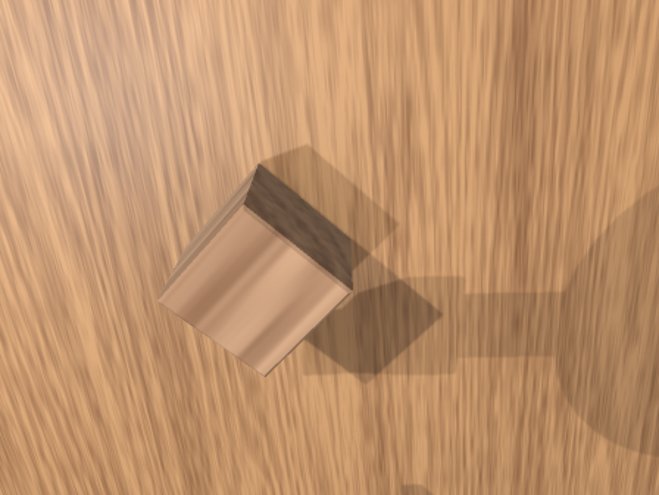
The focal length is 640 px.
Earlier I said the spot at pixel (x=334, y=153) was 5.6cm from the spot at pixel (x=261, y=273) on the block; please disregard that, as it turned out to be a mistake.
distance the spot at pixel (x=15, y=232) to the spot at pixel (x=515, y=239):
12.3cm
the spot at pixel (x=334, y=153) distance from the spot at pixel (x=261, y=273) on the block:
3.7cm
